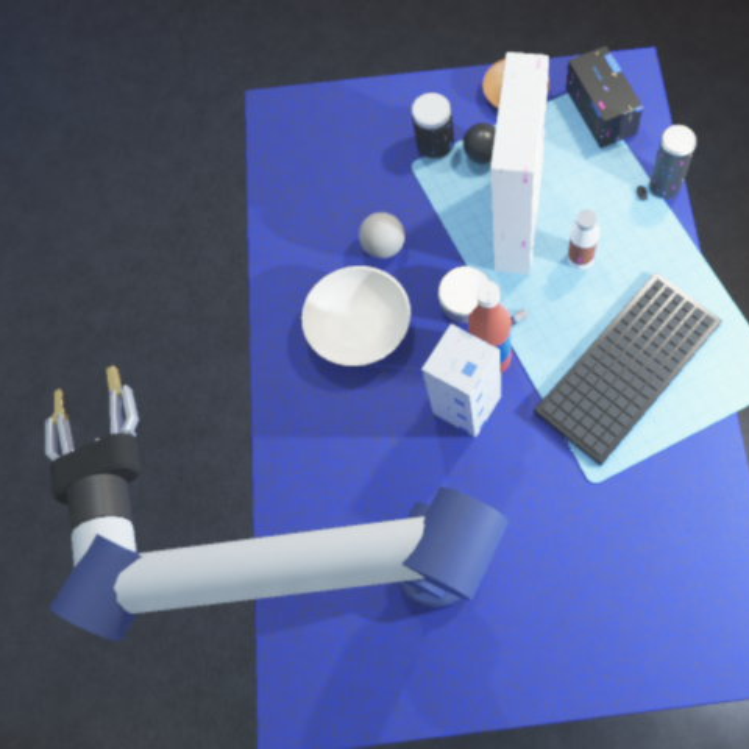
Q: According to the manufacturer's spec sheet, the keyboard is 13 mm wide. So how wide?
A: 13 mm can't be right. It looks like about 12.7 centimeters.
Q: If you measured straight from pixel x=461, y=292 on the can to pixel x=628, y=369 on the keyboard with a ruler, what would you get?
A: 28 centimeters.
